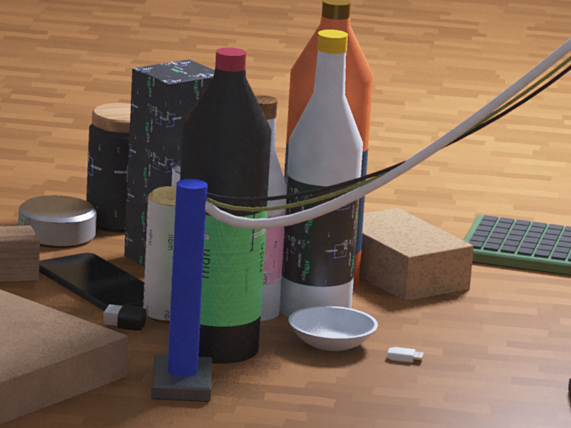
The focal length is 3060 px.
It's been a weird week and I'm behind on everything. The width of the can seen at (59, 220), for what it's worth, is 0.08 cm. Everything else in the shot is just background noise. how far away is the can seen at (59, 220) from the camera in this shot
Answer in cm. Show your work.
0.08 cm can't be right, so I'll go by the picture.
Physical span ≈ 8.4 cm
Edges: (18, 221), (95, 221)
Span in pixels = 95 - 18 = 77 px
Depth = focal length × physical span / span in pixels = 3060 × 8.4 / 77 = 333.8 cm
